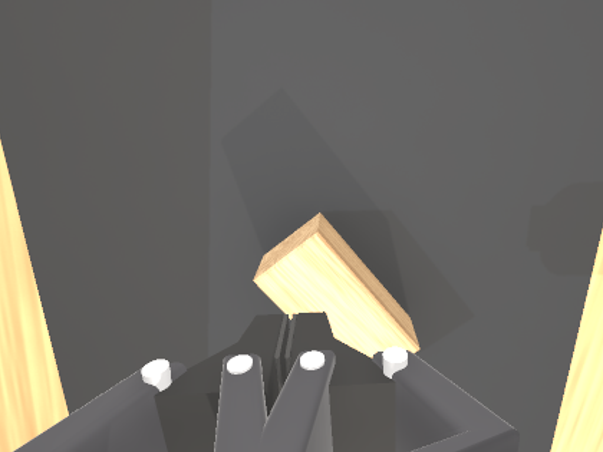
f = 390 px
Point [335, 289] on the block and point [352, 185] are 0.043 m apart.
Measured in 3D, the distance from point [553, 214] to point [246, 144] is 0.133 m.
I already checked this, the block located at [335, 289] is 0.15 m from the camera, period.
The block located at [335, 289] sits 0.15 m from the camera.
